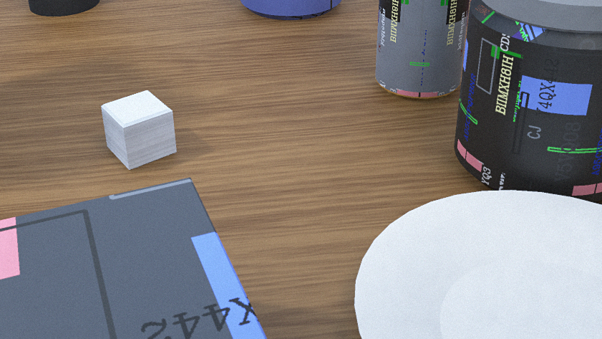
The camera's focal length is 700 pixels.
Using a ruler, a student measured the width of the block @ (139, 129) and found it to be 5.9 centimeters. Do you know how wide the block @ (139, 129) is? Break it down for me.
Real size = 5.9 cm (your figure)
So the width is 5.9 cm.
